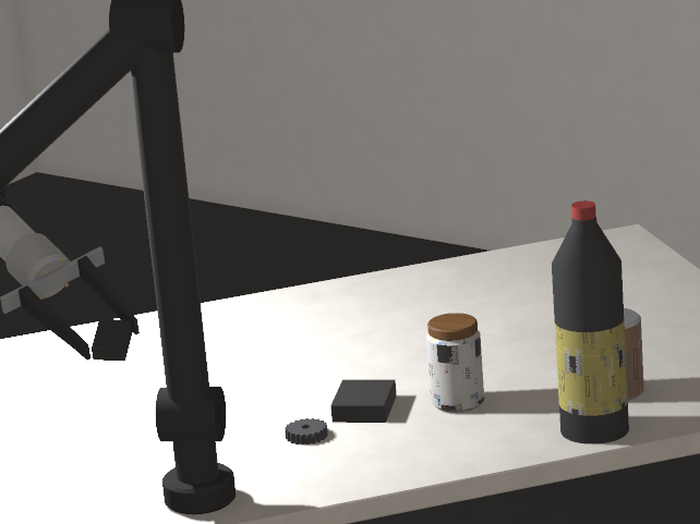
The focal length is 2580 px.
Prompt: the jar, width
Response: I'd say 0.07 m.

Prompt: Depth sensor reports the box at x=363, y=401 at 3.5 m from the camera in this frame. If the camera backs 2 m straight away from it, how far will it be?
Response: Going by the figure you gave, it's 5.5 m.

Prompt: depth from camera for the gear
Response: 3.45 m from the camera.

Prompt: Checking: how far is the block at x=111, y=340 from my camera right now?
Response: Depth: 2.88 m.

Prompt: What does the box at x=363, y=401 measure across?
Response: 0.08 m wide.

